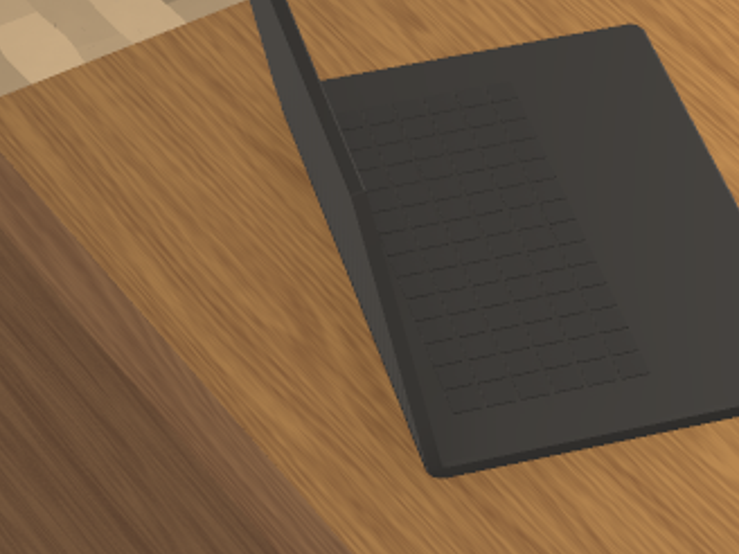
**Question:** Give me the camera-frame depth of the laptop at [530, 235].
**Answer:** About 6.7 ft.

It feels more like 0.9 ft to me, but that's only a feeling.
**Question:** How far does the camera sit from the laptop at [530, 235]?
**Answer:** That's 6.7 ft.

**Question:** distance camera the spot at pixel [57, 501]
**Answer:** Depth: 4.5 ft.

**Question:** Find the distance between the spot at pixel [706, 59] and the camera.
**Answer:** Close to 7.1 ft.

